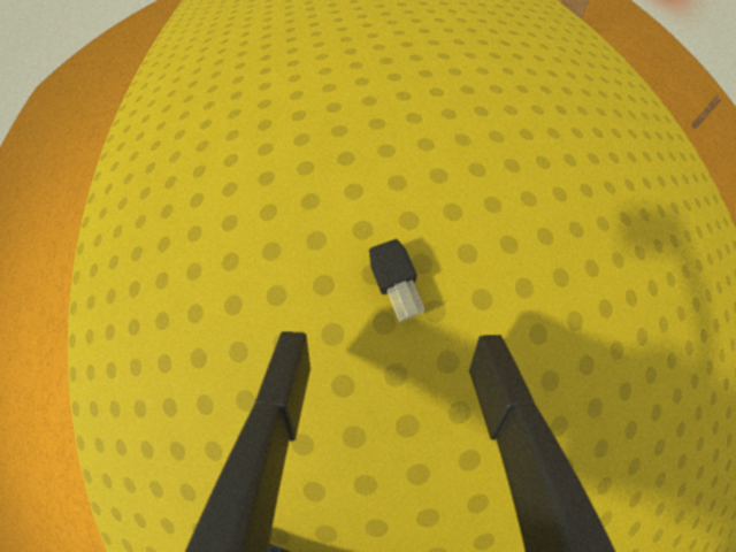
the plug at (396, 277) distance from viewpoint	13.3 cm
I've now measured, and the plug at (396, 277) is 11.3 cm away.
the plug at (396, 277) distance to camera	11.3 cm
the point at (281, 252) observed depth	13.2 cm
